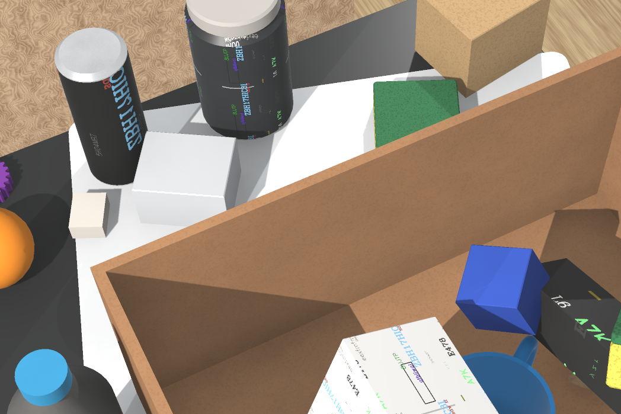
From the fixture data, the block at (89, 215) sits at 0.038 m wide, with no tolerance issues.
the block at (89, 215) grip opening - 0.038 m
